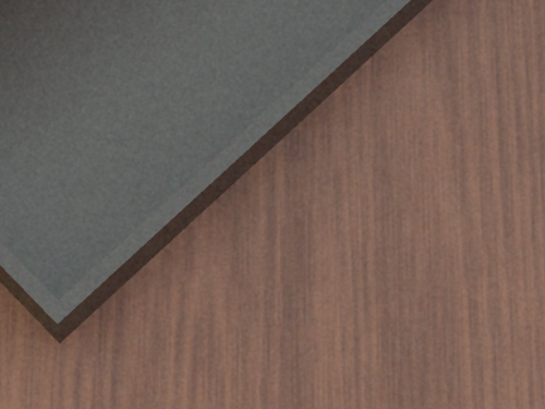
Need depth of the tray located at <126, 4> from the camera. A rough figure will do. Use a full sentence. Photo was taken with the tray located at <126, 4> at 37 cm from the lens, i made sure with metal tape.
The tray located at <126, 4> is at a depth of 37 cm.
